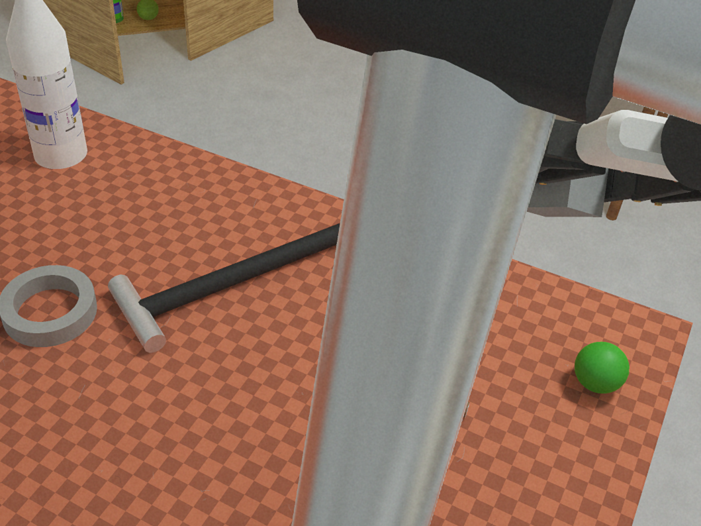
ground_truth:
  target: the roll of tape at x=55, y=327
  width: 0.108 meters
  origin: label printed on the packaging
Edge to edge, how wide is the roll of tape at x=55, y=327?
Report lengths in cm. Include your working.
Actual size = 10.8 cm (your figure)
So the width is 10.8 cm.
